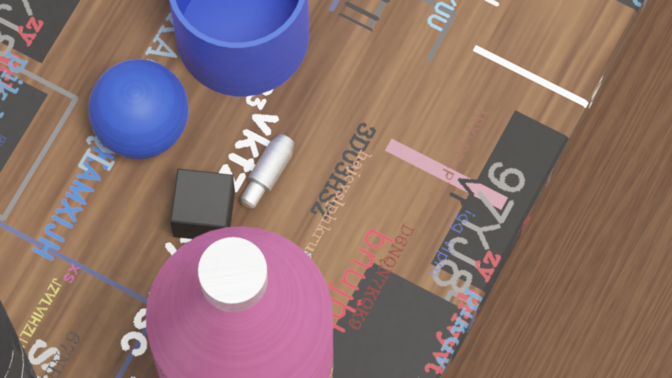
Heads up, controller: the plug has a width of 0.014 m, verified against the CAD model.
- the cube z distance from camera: 1.397 m
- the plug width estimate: 0.014 m
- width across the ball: 0.054 m
